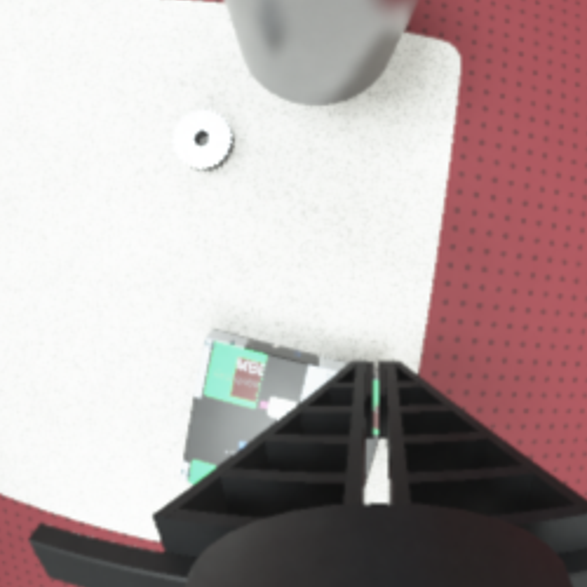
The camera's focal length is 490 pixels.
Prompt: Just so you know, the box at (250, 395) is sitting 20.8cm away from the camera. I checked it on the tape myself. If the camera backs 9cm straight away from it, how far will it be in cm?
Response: 29.8

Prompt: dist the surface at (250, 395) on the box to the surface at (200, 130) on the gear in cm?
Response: 11.8

